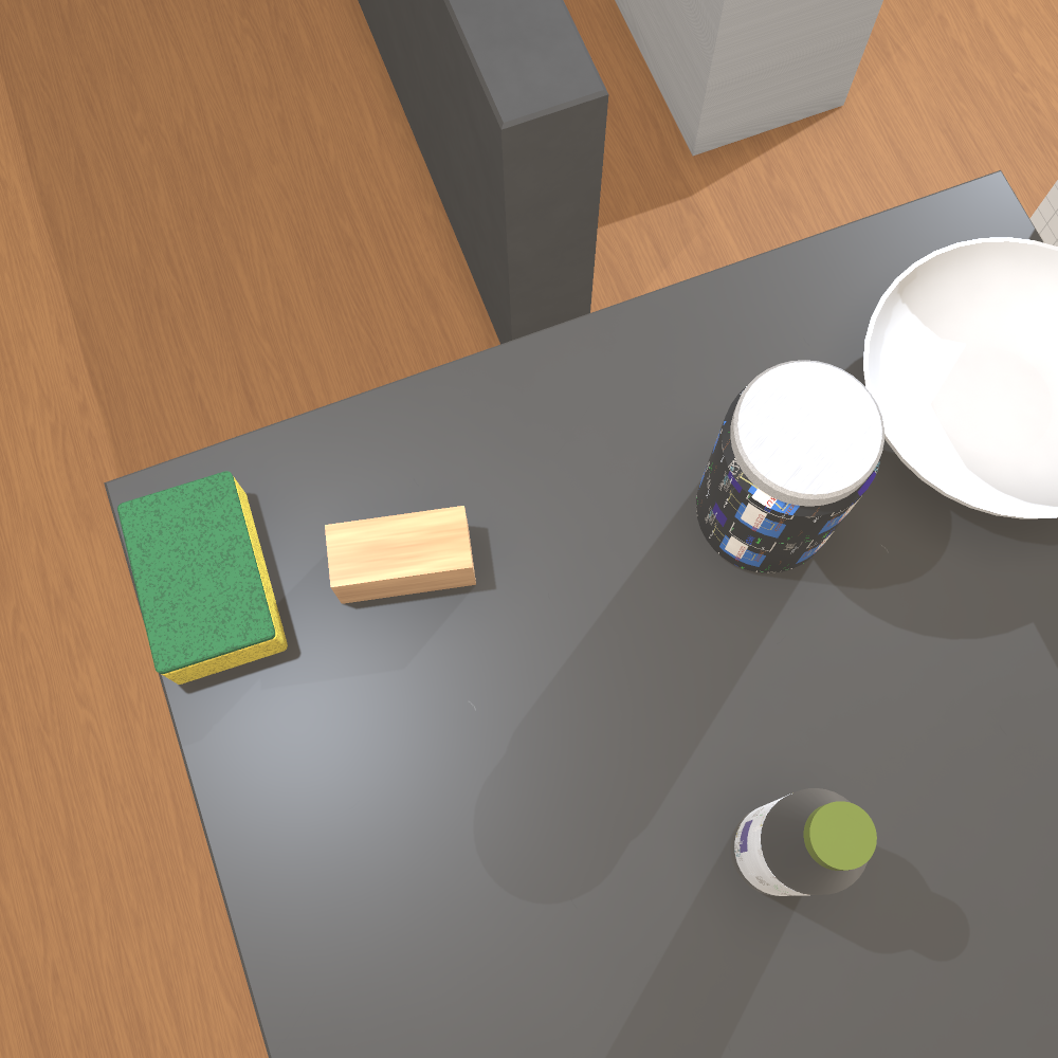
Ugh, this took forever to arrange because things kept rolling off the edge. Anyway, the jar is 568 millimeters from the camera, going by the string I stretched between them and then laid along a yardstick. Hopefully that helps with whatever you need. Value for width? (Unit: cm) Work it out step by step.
Distance = 56.8 cm (as stated)
Opposite edges: (725, 418), (848, 513)
Size in pixels = sqrt((848 - 725)**2 + (513 - 418)**2) = 155 px
Focal length ~ 1160 px
Actual size = distance * size in pixels / focal length = 56.8 * 155 / 1160 = 7.6 cm
